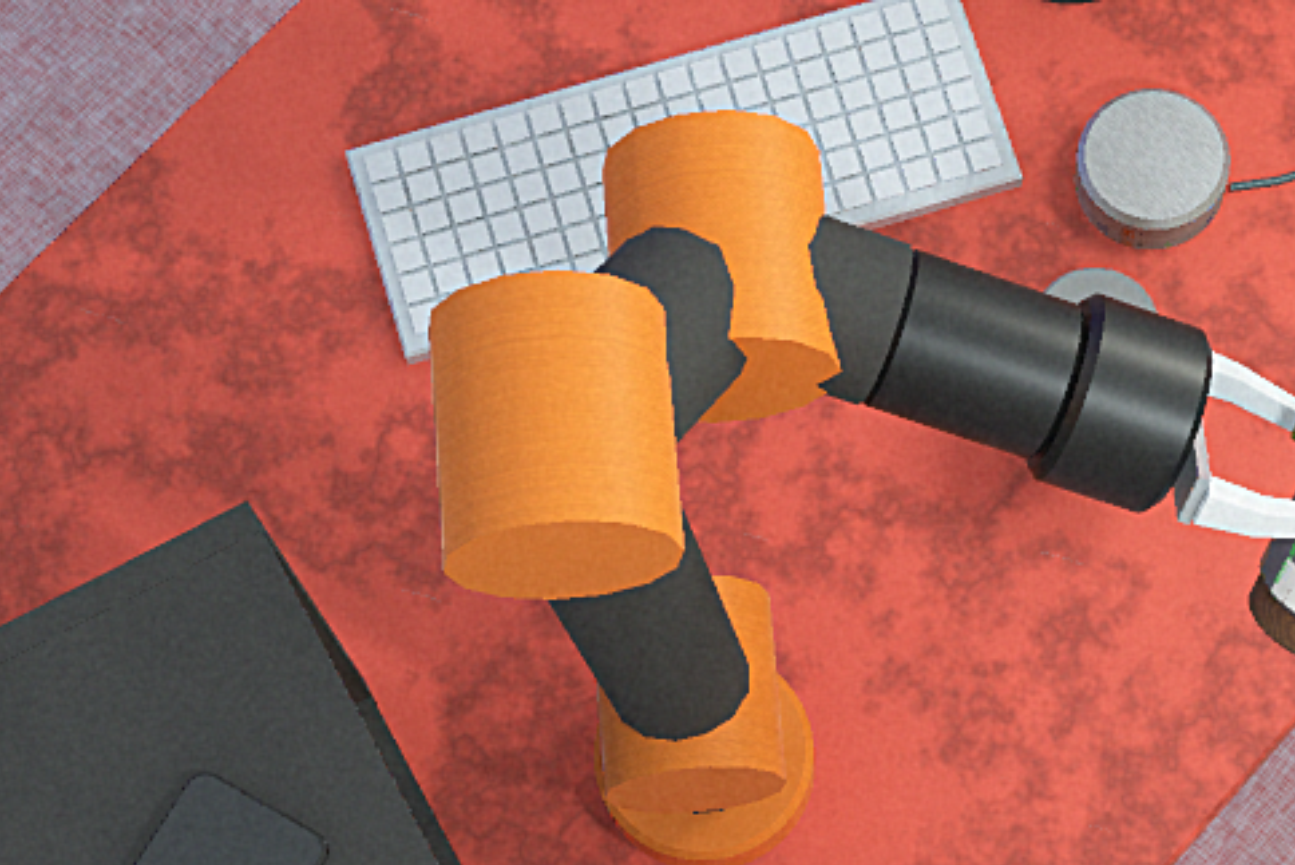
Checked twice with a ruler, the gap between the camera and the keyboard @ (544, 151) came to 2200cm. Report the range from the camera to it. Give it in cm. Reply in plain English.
It looks closer to 165cm, so I'd double-check that 2200cm.
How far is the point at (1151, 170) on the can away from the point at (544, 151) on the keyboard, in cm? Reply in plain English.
Straight line: 34cm.
